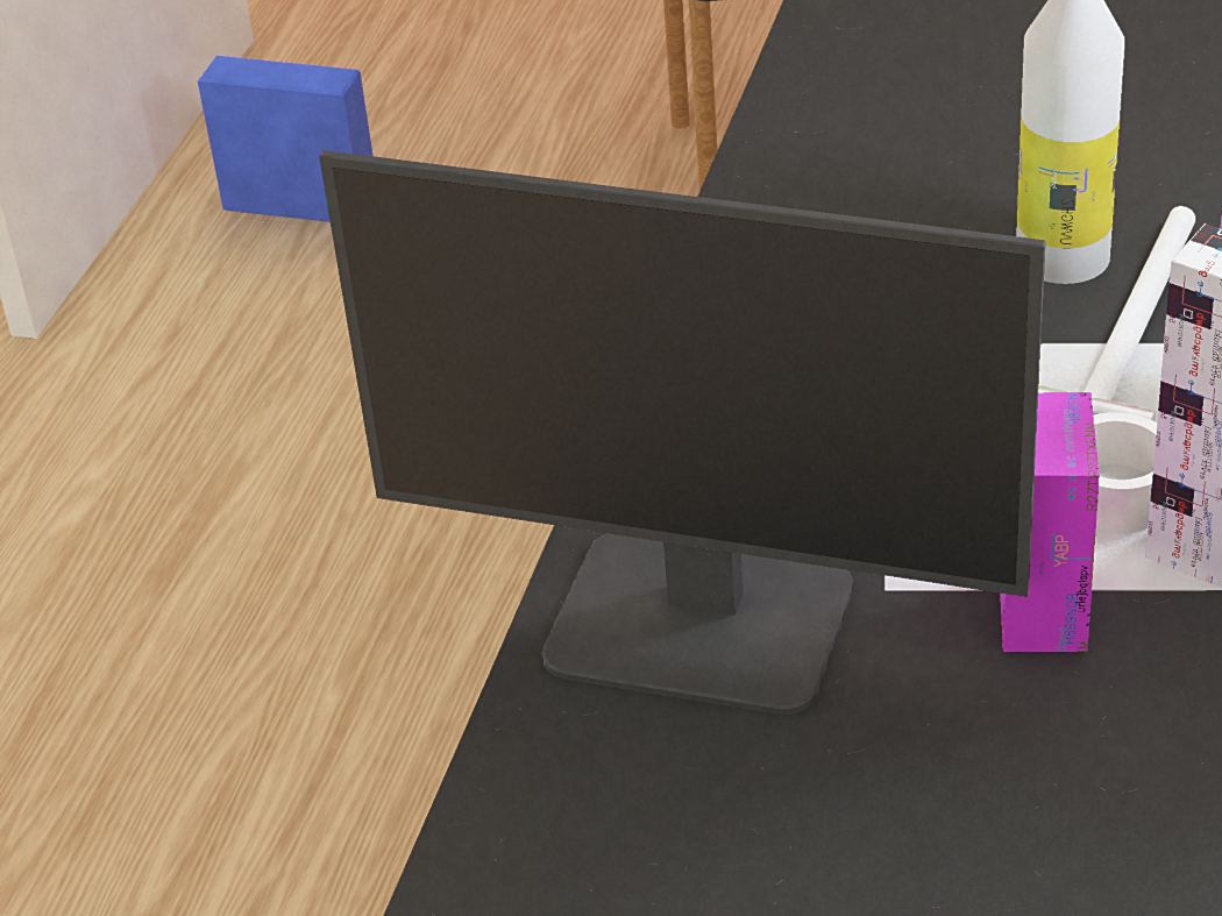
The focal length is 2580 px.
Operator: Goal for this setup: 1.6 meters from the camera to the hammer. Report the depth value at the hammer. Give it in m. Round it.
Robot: 2.3
